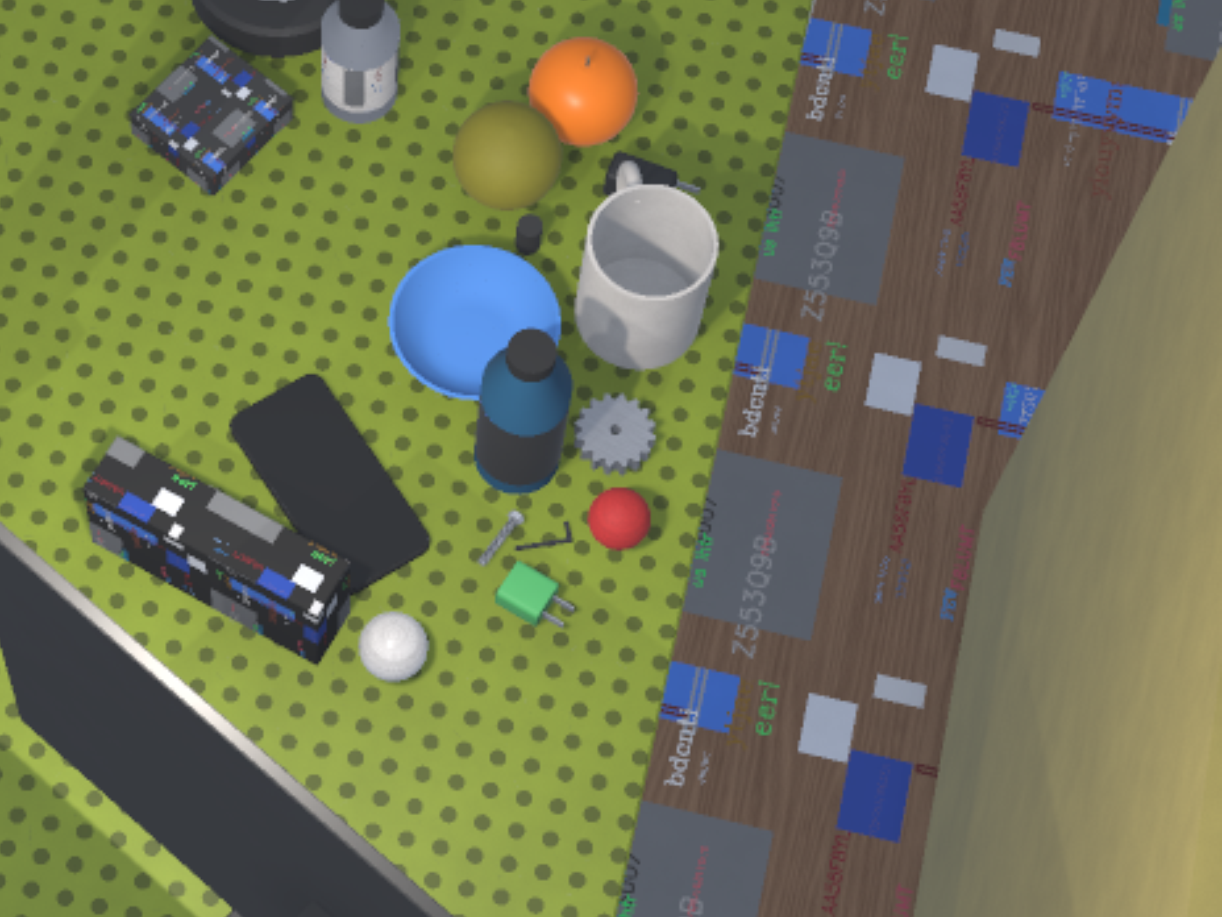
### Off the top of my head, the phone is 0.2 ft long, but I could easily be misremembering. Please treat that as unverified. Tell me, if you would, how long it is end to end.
approximately 0.5 ft

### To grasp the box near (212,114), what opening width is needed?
approximately 0.3 ft

